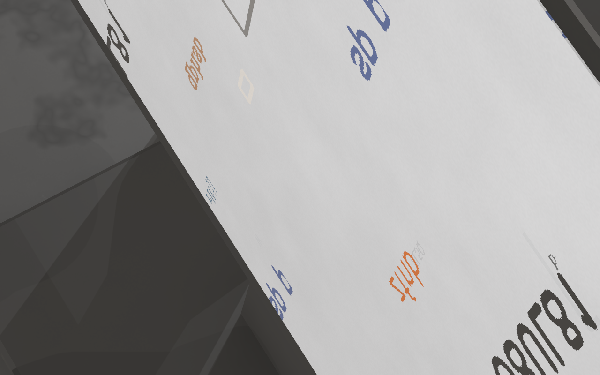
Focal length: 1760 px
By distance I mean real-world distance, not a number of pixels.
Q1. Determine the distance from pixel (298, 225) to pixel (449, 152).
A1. 0.14 metres.

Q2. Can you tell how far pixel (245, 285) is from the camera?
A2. 0.72 metres.

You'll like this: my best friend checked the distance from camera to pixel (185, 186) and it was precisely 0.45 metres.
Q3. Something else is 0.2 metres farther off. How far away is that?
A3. 0.65 metres.

